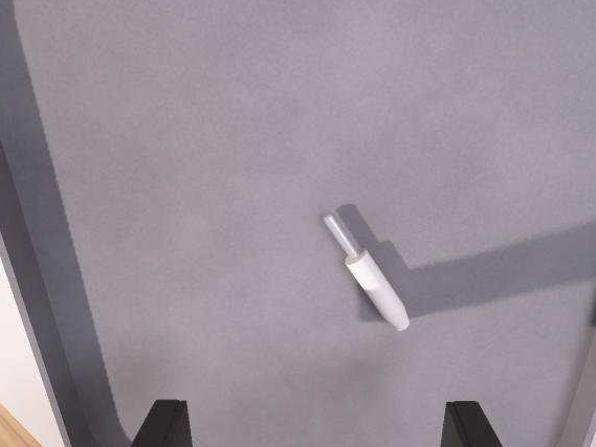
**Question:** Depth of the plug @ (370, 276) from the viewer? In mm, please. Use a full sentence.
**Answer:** The camera is separated from the plug @ (370, 276) by 150 mm.

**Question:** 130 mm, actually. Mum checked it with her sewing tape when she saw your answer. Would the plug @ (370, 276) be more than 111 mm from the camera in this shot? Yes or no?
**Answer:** yes

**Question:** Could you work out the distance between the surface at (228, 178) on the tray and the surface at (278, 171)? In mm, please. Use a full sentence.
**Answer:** Between the surface at (228, 178) on the tray and the surface at (278, 171), the distance is 14 mm.

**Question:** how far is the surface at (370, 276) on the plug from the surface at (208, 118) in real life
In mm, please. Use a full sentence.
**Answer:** The surface at (370, 276) on the plug and the surface at (208, 118) are 63 mm apart.

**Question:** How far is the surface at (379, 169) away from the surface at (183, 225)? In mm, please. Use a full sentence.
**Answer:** The Euclidean distance from the surface at (379, 169) to the surface at (183, 225) measures 59 mm.

